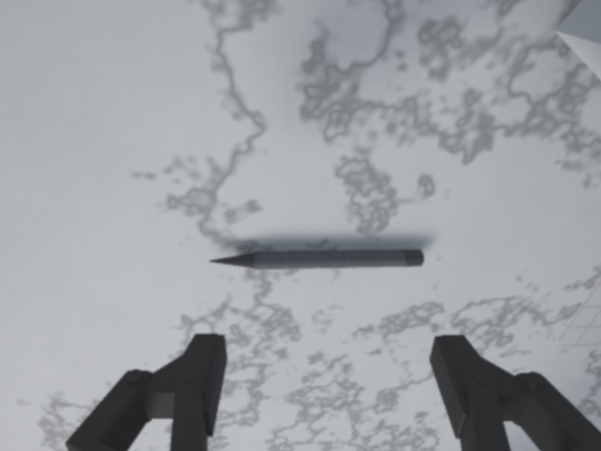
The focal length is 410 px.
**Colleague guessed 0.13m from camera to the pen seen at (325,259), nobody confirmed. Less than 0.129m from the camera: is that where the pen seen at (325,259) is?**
No.

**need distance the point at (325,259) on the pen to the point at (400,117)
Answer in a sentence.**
A string stretched from the point at (325,259) on the pen to the point at (400,117) would measure 0.071m.

